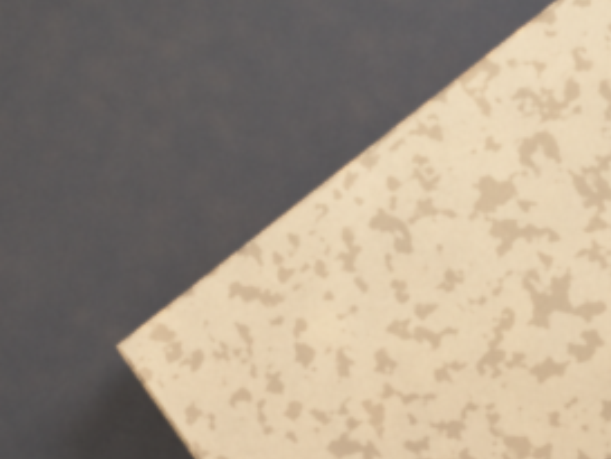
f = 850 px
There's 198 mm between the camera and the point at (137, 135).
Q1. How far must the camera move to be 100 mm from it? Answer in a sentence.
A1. Going by the figure you gave, it's 98 mm.

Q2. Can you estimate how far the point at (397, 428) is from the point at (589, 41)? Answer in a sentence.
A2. I get 78 mm.

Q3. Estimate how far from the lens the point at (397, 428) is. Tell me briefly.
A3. 155 mm from the camera.

